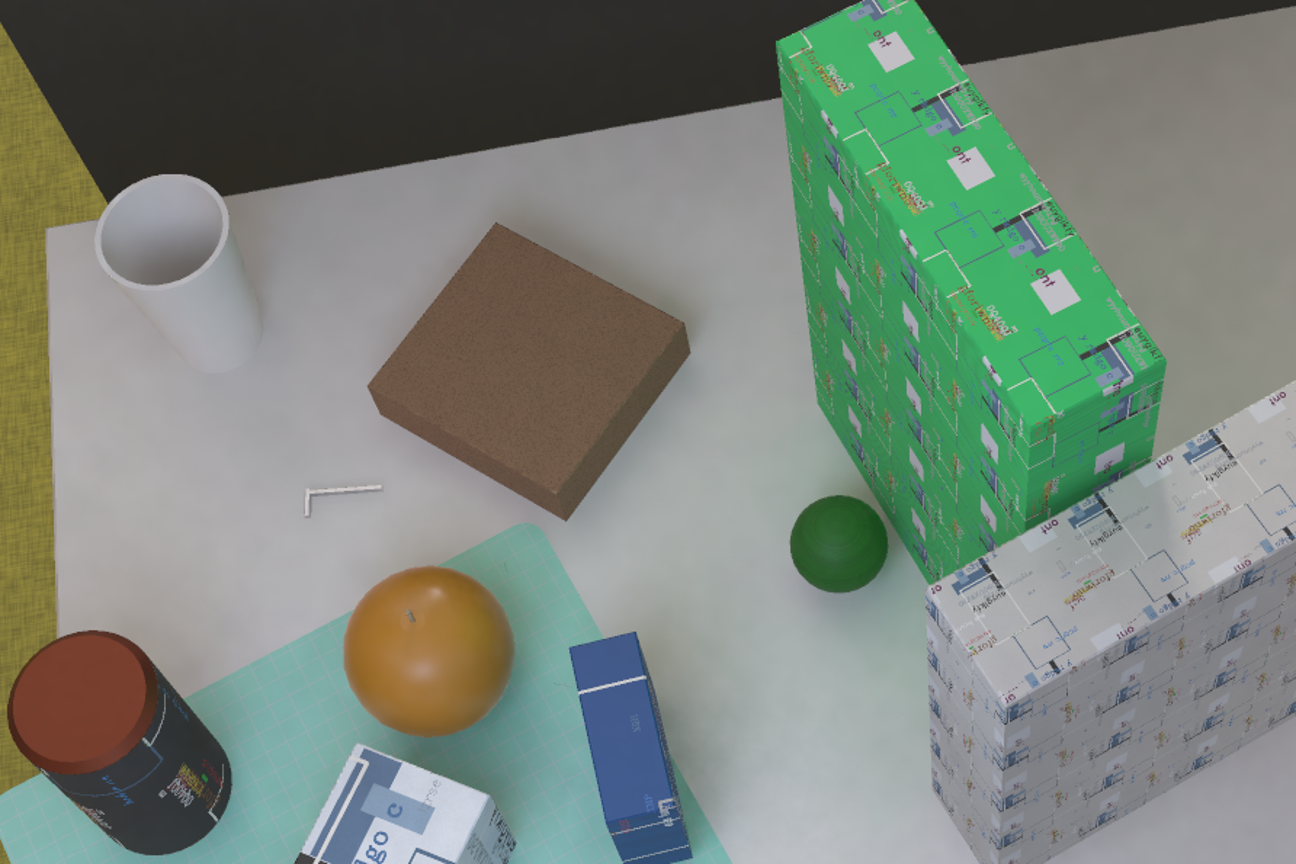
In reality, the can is 6.4 cm wide.
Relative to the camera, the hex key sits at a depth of 117.7 cm.
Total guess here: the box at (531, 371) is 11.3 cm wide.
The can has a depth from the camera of 100 cm.
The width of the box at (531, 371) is 12.1 cm.
